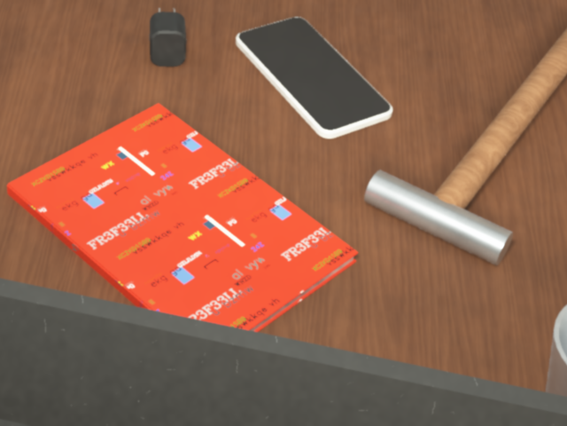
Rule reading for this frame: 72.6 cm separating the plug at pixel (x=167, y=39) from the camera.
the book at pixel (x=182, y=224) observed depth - 63.6 cm
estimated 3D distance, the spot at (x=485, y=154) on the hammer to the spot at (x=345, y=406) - 23.8 cm
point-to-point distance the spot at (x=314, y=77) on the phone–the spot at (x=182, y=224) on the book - 15.3 cm
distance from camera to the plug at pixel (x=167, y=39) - 72.6 cm
